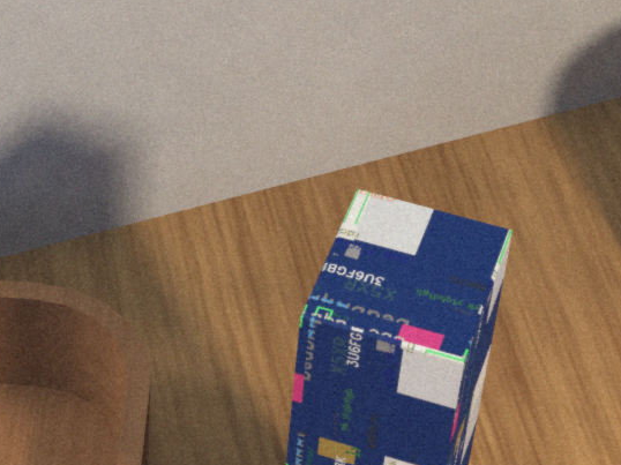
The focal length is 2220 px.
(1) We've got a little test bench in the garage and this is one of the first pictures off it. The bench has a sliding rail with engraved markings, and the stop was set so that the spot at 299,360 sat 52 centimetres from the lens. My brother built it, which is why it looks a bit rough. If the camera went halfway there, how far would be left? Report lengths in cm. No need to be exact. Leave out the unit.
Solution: 26
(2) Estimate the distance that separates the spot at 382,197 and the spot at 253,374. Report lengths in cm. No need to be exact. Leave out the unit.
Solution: 20
